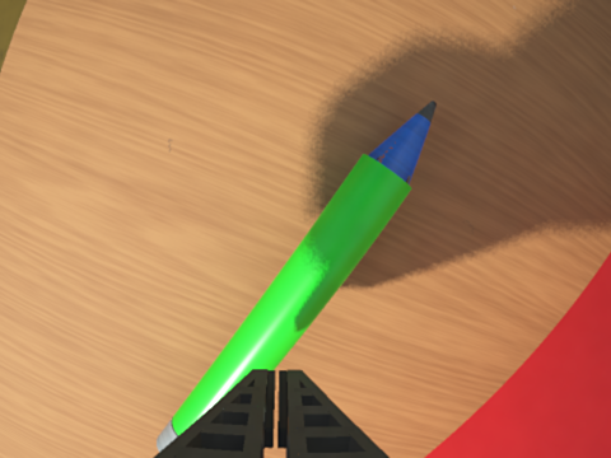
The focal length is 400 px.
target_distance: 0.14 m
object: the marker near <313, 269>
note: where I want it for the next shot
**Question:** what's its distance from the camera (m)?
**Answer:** 0.108 m.

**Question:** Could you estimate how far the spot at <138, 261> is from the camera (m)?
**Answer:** 0.12 m.

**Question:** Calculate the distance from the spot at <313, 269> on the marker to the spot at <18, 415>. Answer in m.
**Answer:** 0.149 m.

